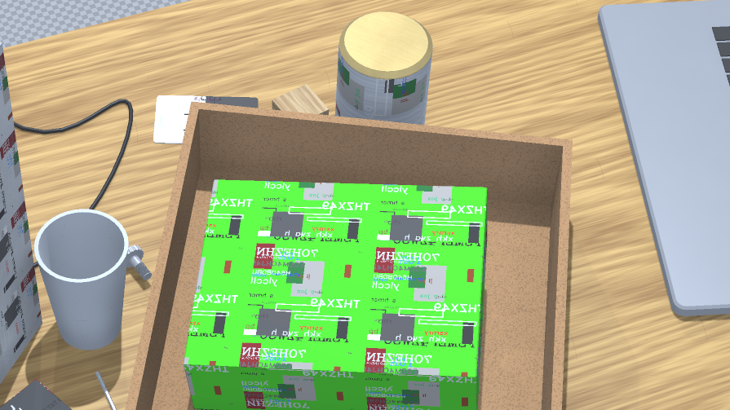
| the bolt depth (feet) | 4.8 |
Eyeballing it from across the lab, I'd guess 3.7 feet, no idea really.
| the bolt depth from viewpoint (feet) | 4.8 |
